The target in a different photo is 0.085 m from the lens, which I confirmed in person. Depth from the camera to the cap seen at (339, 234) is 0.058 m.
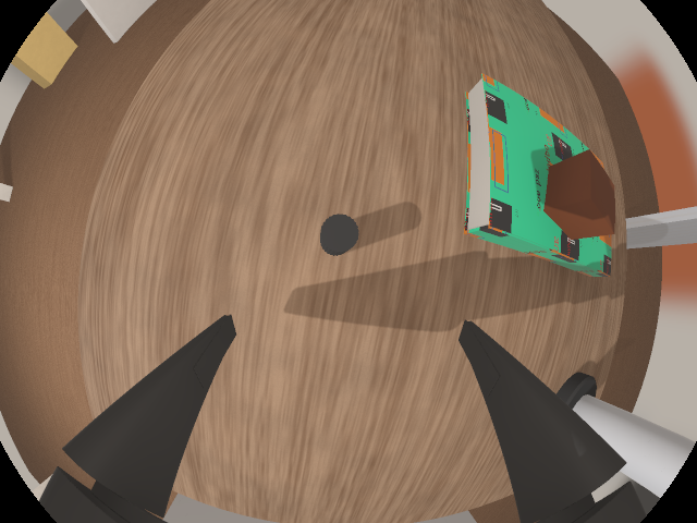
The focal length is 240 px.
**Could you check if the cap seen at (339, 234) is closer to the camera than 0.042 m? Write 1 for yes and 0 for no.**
0

